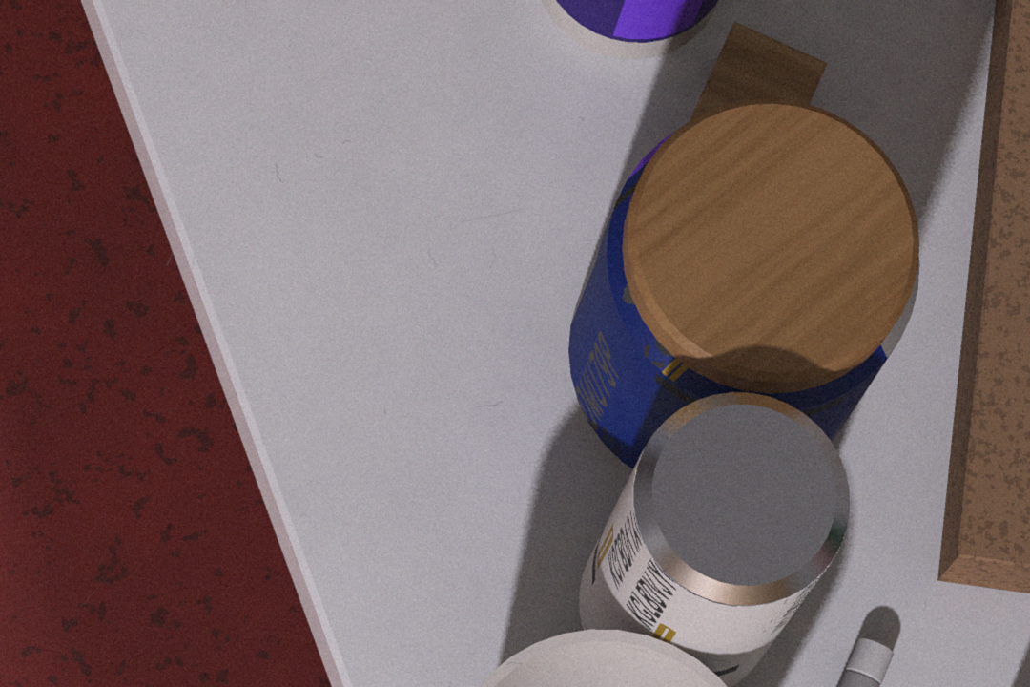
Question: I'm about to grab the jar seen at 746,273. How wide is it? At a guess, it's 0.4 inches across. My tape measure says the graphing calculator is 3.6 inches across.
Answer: 2.8 inches.

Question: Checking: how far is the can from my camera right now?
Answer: 44.5 inches.

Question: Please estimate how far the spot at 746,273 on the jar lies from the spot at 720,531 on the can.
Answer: 2.8 inches.

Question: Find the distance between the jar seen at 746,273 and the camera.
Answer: 45.8 inches.

